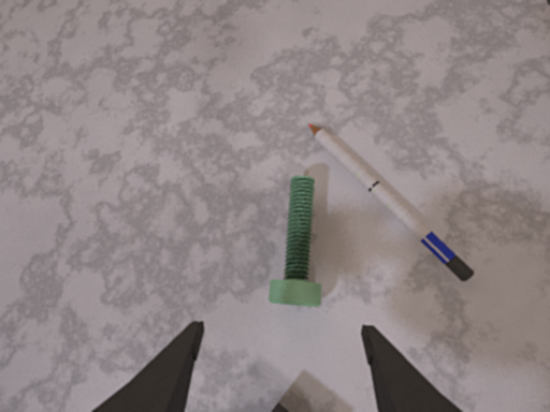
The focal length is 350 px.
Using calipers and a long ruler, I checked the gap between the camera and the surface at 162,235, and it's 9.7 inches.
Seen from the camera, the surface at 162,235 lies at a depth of 9.7 inches.
